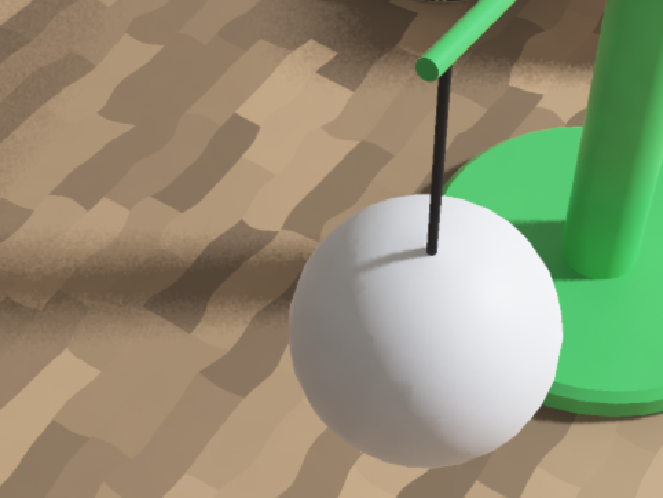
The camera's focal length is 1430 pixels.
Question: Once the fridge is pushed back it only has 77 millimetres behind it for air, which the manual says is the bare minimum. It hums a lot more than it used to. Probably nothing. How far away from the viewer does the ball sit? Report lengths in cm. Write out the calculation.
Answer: Physical span ≈ 6.4 cm
Opposite edges: (289, 330), (561, 330)
Apparent span = 561 - 289 = 272 px
Depth = focal length × physical span / apparent span = 1430 × 6.4 / 272 = 33.6 cm
